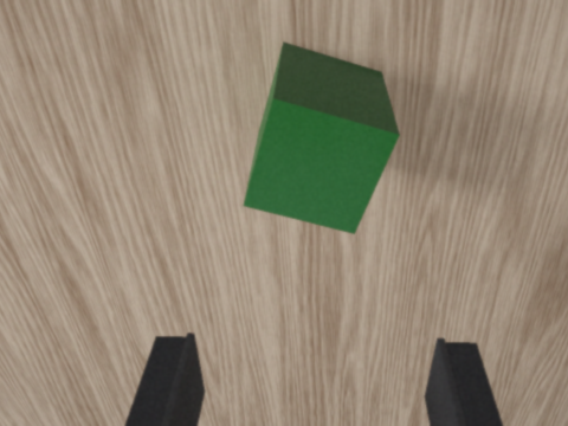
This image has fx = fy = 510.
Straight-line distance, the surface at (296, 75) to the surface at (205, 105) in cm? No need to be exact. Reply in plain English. Straight-line distance, the surface at (296, 75) to the surface at (205, 105): 5 centimeters.
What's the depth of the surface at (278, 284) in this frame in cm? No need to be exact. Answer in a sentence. Along the camera's viewing axis, the surface at (278, 284) is 24 centimeters out.
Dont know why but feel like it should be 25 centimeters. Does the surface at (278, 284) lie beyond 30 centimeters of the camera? no
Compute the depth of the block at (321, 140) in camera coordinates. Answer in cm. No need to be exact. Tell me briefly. The scene depth at the block at (321, 140) is 14 centimeters.
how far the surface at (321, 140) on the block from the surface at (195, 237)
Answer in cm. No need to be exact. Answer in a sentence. Measured point to point, the surface at (321, 140) on the block and the surface at (195, 237) are 10 centimeters apart.
